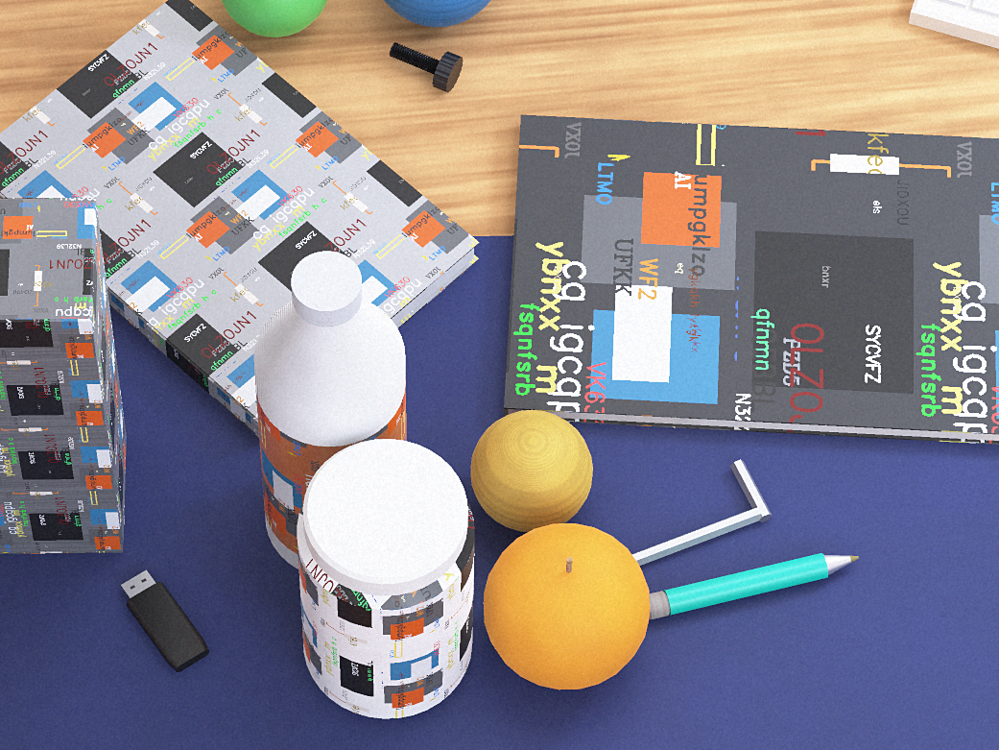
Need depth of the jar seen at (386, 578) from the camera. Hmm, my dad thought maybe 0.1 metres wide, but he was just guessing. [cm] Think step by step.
True span ≈ 7.6 cm
Endpoints: (299, 578), (473, 578)
Span in the image = 473 - 299 = 174 px
Focal length ≈ 4030 px
Depth = focal length · true span / span in the image = 4030 · 7.6 / 174 = 176.0 cm
